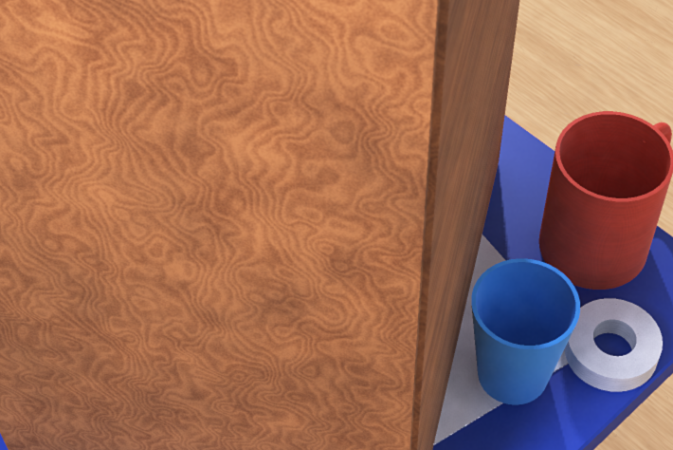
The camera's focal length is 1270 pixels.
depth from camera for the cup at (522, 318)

Around 933 mm

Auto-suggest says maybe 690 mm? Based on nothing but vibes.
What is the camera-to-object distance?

Around 933 mm

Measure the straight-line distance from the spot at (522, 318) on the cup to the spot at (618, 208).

Around 107 mm

